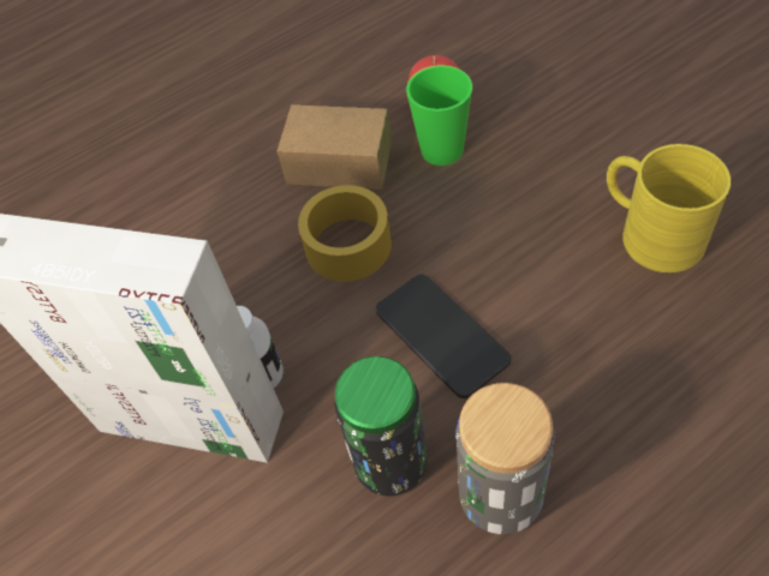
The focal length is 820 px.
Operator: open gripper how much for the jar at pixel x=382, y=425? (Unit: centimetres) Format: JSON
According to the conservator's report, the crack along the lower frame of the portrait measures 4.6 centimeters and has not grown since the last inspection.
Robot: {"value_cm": 6.5}
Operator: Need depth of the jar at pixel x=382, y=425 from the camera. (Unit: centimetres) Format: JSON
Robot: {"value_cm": 62.6}
